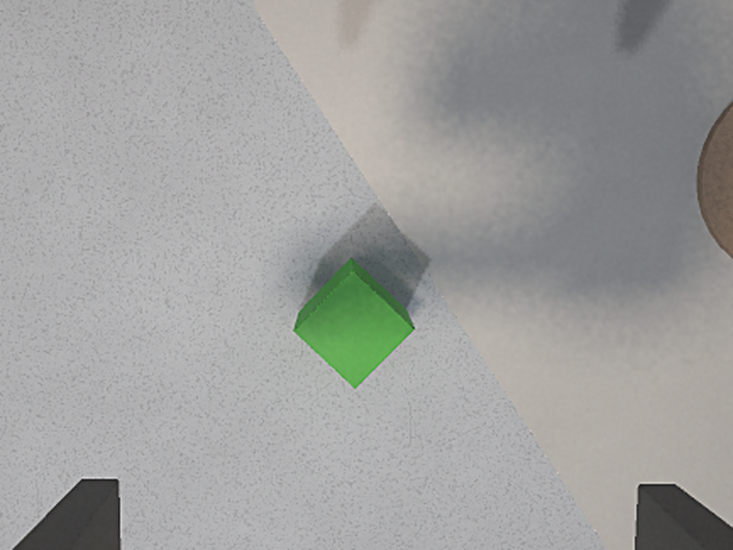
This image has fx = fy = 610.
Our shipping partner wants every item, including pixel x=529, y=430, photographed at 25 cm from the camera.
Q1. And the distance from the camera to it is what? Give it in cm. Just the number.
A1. 27.7

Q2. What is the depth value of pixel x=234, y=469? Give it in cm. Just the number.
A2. 27.5

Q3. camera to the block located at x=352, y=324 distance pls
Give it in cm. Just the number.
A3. 23.2

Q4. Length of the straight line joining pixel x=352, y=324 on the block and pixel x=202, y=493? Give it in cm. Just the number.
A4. 11.4

